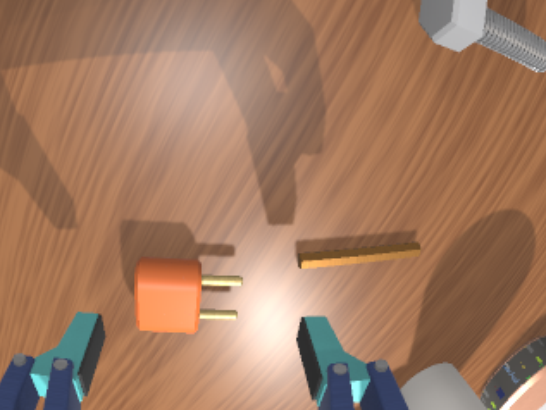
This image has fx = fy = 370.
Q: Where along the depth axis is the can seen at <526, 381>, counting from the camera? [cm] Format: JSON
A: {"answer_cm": 22.1}
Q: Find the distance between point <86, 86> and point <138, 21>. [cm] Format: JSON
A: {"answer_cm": 3.1}
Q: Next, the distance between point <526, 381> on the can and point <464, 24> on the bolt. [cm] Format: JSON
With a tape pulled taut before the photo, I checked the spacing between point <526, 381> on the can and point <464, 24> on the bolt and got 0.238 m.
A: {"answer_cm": 23.8}
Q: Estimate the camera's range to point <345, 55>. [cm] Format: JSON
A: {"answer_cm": 12.3}
